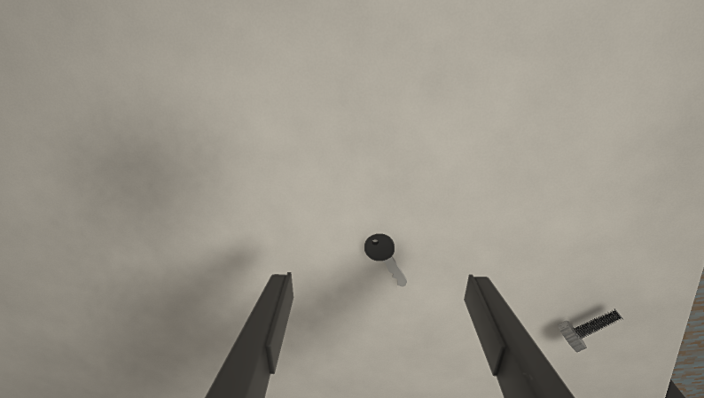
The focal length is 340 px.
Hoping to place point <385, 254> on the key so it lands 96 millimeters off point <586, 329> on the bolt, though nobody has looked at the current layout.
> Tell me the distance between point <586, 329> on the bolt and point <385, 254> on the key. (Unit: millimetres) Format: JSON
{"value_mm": 142}
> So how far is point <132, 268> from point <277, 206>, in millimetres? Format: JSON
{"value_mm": 121}
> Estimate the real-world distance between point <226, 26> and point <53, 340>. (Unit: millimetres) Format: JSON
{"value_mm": 300}
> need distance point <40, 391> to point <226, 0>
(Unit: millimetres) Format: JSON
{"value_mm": 396}
